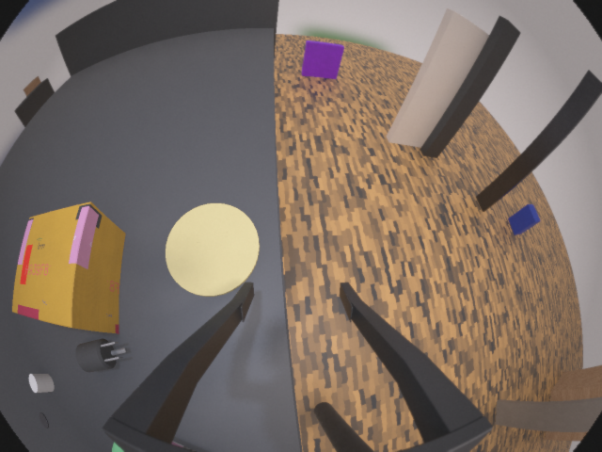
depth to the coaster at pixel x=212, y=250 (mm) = 179
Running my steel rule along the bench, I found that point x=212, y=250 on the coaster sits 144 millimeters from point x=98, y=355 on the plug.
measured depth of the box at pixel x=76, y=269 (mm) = 97
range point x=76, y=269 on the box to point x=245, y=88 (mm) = 344
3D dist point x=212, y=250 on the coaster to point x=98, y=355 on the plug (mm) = 144
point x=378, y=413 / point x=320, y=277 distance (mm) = 798
